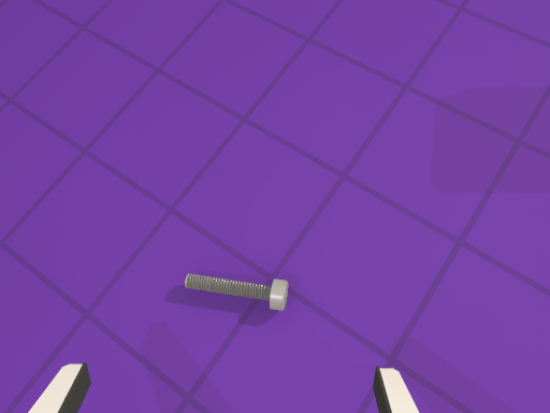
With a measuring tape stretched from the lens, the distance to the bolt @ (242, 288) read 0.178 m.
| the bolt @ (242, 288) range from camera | 0.178 m. |
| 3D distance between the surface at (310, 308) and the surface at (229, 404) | 0.048 m. |
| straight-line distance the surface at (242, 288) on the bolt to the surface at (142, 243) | 0.053 m. |
